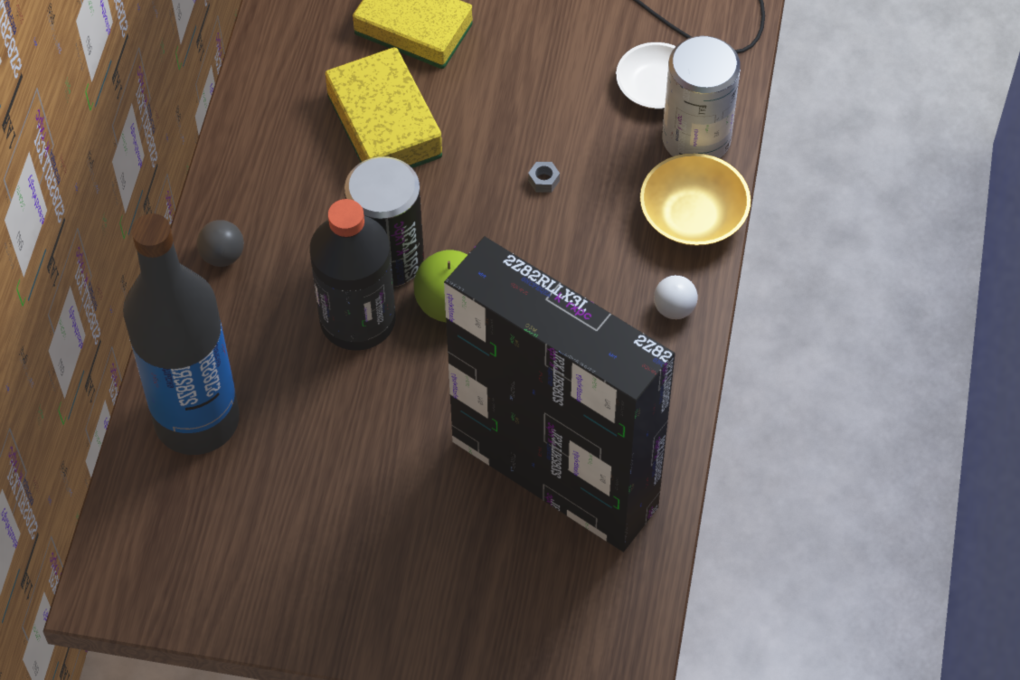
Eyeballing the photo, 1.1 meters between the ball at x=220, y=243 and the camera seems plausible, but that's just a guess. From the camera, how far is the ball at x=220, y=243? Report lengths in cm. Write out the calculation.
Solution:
Real size ≈ 4.2 cm
Edges: (197, 243), (243, 243)
Apparent size = 243 - 197 = 46 px
Focal length ≈ 2370 px
Depth = focal length · real size / apparent size = 2370 · 4.2 / 46 = 216.4 cm
